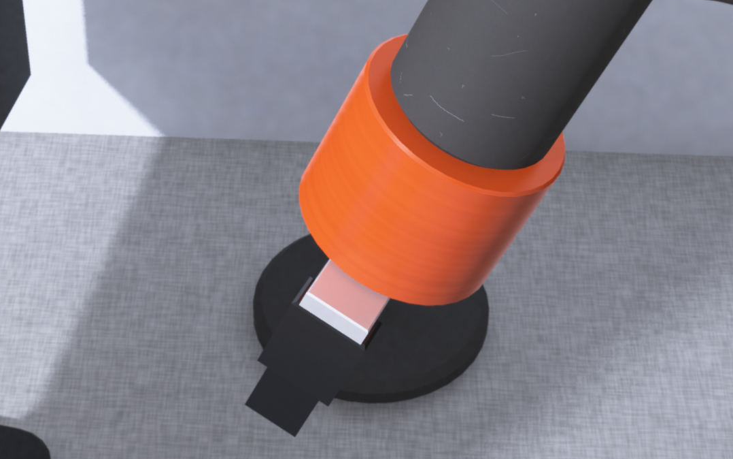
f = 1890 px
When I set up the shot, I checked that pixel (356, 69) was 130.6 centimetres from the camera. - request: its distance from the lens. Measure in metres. 1.306
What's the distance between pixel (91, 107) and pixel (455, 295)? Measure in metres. 0.781
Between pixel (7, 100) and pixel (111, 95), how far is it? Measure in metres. 0.131
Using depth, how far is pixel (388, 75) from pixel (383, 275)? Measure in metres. 0.061
